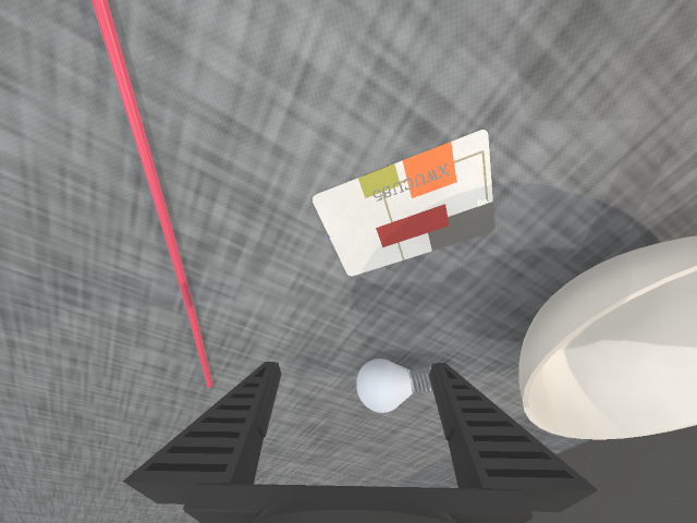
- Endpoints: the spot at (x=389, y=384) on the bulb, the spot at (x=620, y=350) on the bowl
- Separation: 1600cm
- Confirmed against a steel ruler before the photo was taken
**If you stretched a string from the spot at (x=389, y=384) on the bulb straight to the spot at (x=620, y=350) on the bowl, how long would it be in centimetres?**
About 17cm, going by the photo. Is 1600cm a typo?

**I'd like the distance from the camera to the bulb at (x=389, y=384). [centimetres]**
17cm.

